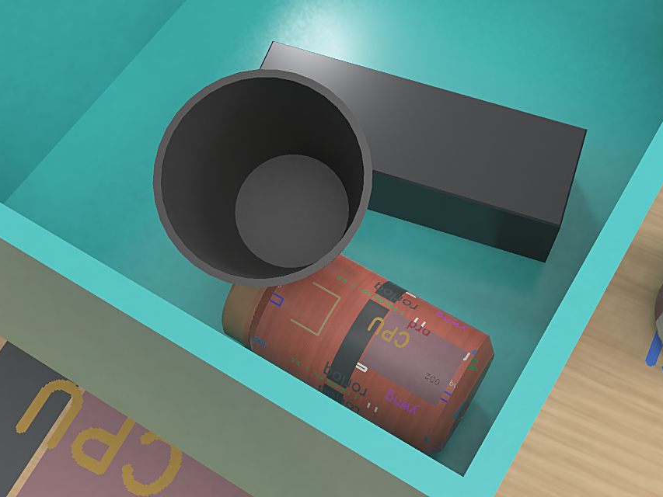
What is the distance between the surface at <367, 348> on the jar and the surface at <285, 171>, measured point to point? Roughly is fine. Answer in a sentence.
The 3D distance between the surface at <367, 348> on the jar and the surface at <285, 171> comes to 3 inches.

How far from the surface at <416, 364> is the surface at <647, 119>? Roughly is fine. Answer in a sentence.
Between the surface at <647, 119> and the surface at <416, 364>, the distance is 9 inches.

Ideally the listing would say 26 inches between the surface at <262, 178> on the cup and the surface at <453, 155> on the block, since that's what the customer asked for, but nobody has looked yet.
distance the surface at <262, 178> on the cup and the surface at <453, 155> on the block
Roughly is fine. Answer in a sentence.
From the surface at <262, 178> on the cup to the surface at <453, 155> on the block it is 4 inches.

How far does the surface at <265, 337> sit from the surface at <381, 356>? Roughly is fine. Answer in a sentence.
As the crow flies, the surface at <381, 356> to the surface at <265, 337> is 2 inches.

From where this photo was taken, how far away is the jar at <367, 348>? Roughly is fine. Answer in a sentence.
The jar at <367, 348> has a depth from the camera of 17 inches.

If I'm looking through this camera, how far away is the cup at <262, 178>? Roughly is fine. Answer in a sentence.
The camera is separated from the cup at <262, 178> by 17 inches.

